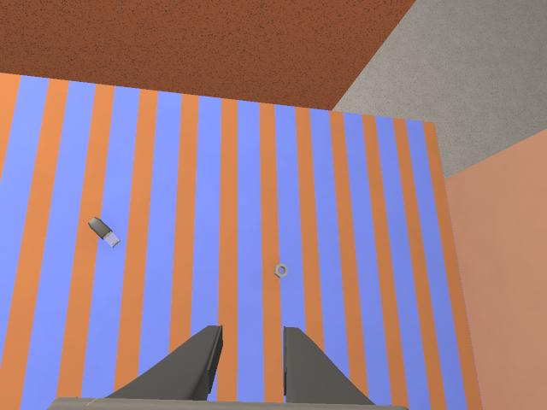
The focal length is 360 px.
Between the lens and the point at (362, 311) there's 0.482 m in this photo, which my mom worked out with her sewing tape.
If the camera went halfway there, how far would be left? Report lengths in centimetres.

It works out to 24.1 cm.

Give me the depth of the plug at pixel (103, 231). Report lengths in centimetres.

The depth is 41.8 cm.

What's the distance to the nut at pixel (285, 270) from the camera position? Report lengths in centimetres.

46.5 cm from the camera.

